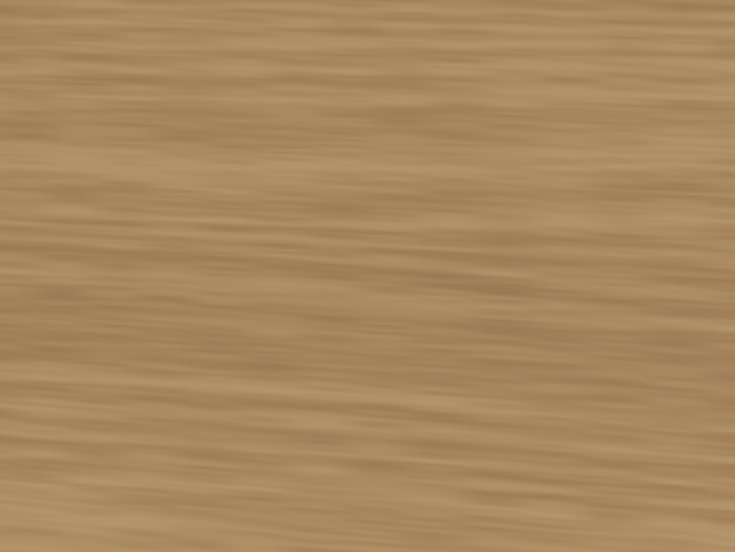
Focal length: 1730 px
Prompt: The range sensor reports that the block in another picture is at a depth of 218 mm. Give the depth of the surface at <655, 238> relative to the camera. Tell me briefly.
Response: It's about 176 mm away.

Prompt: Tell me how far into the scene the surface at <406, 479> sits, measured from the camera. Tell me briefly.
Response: I'd estimate 170 mm.

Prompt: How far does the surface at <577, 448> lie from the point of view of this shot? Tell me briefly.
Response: About 171 mm.

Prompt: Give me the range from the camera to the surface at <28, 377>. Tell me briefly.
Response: 175 mm, roughly.

